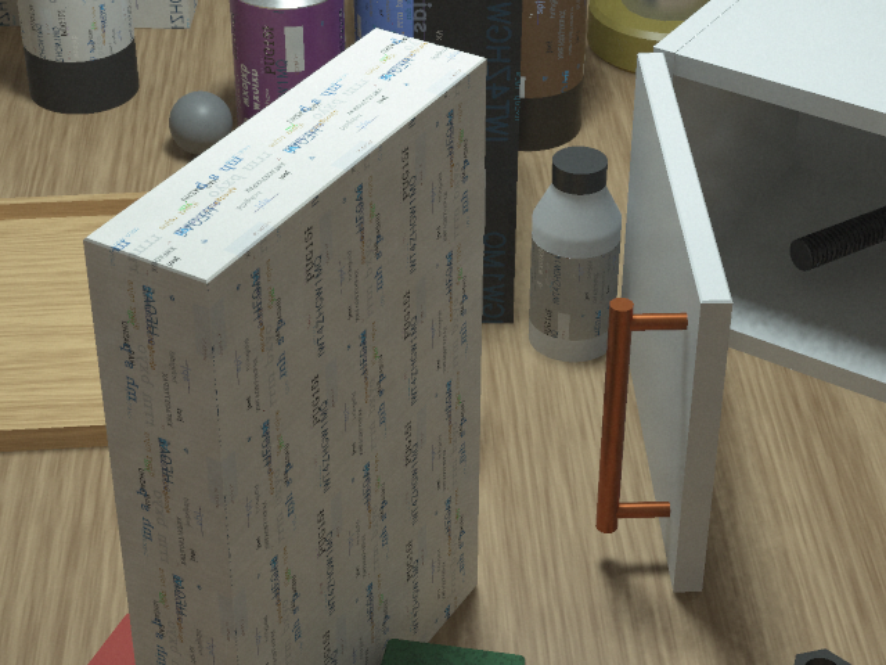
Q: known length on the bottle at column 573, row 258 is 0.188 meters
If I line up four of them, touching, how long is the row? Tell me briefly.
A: Going by the figure you gave, it's 0.752 meters.
